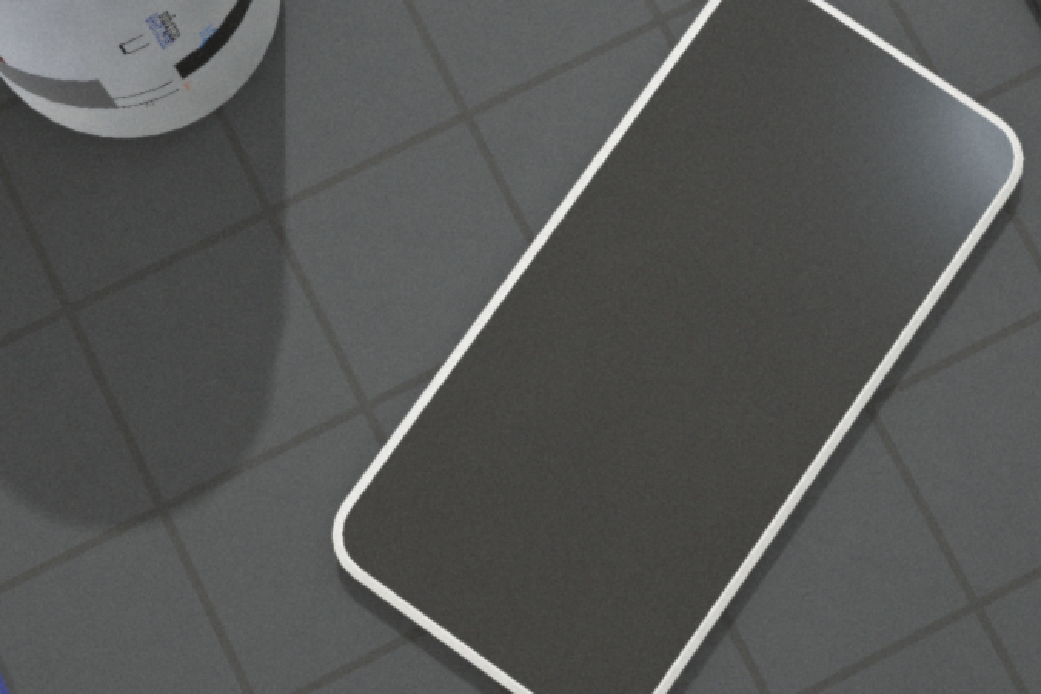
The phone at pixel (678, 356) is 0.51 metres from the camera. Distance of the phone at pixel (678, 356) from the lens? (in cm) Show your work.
Depth ≈ 51.0 cm, as given
There's nothing to calculate: the depth is 51.0 cm.
